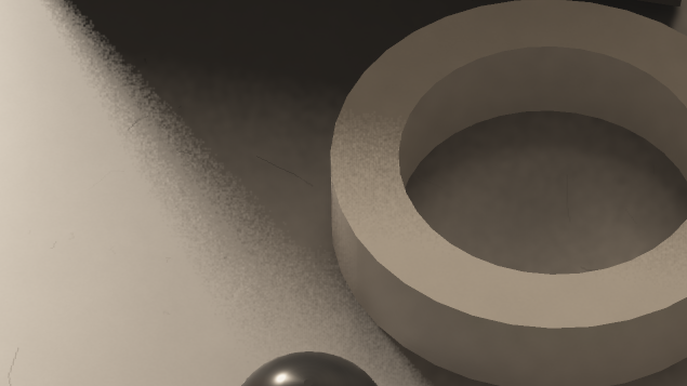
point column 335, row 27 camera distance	102.9 centimetres
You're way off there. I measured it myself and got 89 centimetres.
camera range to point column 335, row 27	89 centimetres
